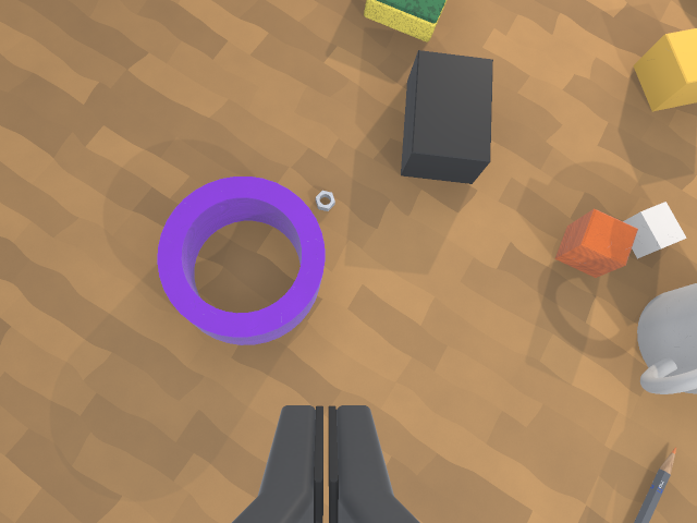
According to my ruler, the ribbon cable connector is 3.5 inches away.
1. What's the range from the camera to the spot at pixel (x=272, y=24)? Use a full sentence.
The spot at pixel (x=272, y=24) is at a depth of 18 inches.
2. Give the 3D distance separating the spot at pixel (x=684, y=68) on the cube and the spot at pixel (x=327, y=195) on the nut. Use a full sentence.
Measured point to point, the spot at pixel (x=684, y=68) on the cube and the spot at pixel (x=327, y=195) on the nut are 11 inches apart.
